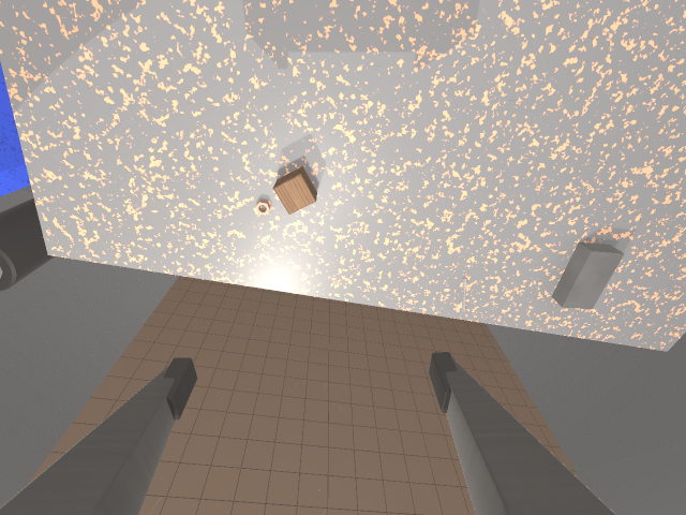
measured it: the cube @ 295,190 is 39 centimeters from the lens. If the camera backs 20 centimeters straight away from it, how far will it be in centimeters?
59
